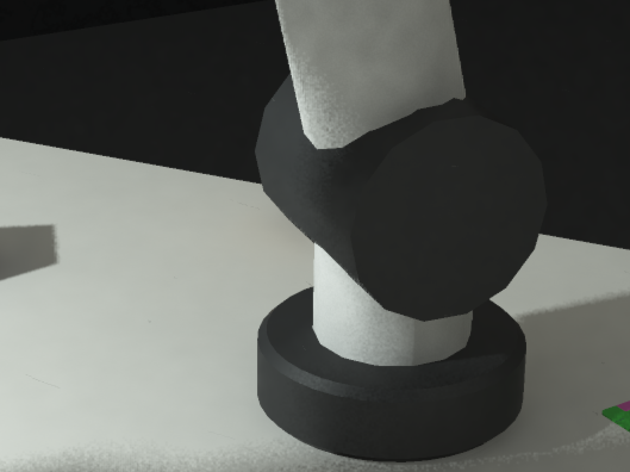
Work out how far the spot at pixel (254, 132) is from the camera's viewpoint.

Around 332.6 centimeters.

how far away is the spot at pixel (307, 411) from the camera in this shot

The spot at pixel (307, 411) sits about 88.6 centimeters away.

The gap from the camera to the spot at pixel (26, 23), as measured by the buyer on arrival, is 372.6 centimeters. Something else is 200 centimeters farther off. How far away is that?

It works out to 572.6 centimeters.

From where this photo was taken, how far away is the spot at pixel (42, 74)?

That's 355.9 centimeters.

